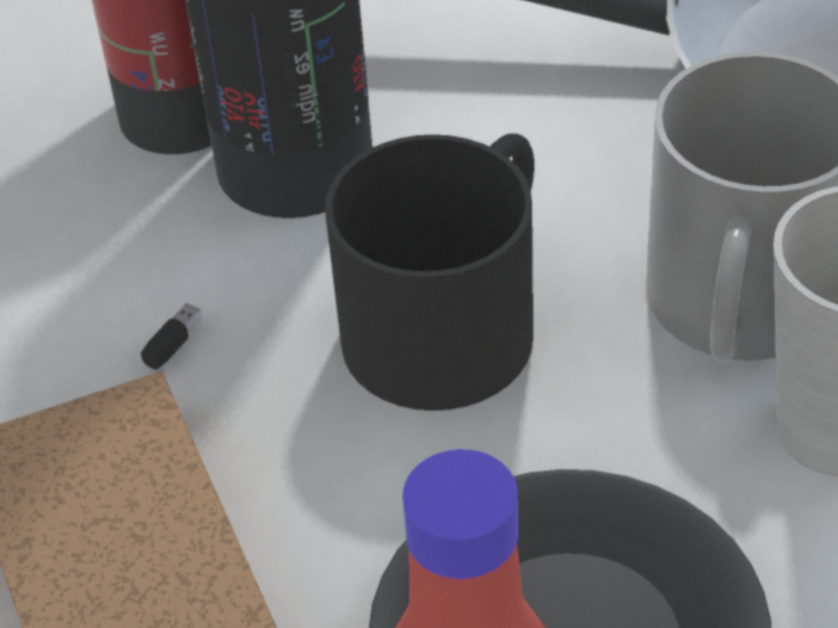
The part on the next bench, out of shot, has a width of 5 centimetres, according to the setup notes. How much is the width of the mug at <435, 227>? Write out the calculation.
Depth ≈ 79.2 cm
Edge pixels: (332, 271), (533, 271)
Size in the image = 533 − 332 = 201 px
Focal length ≈ 1920 px
Physical size = depth × size in the image / focal length = 79.2 × 201 / 1920 = 8.3 cm
